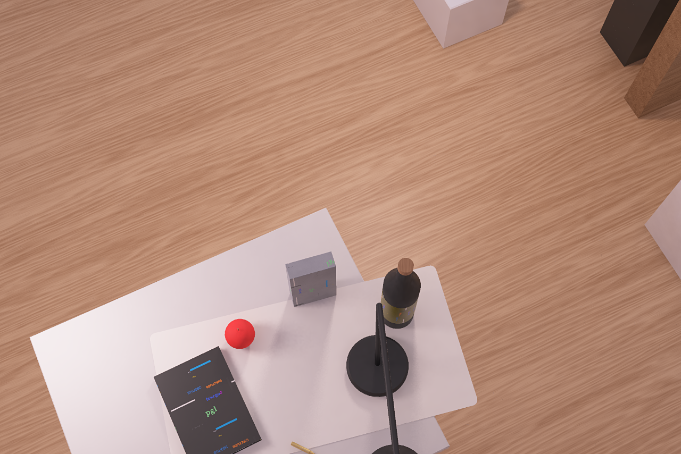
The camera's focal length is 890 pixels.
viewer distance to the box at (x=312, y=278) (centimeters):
183
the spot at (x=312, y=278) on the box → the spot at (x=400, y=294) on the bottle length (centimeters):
19
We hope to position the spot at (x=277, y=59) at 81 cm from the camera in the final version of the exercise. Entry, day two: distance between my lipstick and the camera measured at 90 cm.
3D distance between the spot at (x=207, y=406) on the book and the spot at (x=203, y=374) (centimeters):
7
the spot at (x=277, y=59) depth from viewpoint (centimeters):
314
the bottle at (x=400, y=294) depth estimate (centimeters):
176
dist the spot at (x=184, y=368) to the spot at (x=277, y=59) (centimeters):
153
